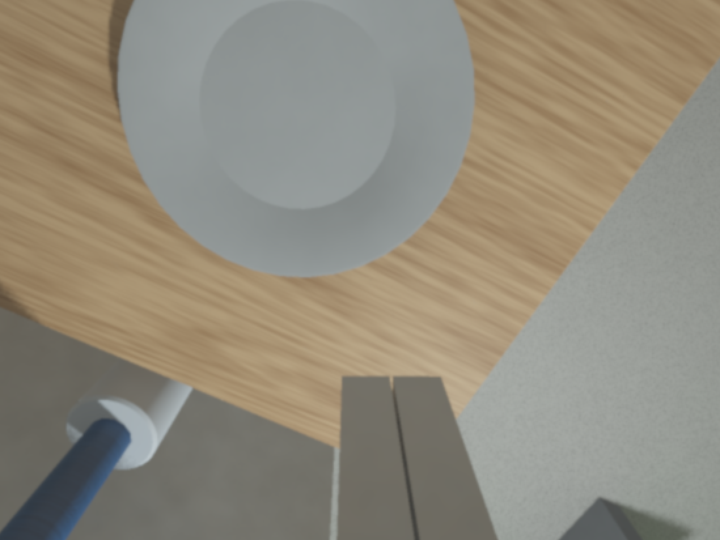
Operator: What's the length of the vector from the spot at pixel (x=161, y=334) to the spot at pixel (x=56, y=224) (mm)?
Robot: Looks like 130 mm.
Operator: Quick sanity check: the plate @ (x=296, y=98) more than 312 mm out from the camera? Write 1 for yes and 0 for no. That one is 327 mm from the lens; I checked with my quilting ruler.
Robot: 1.
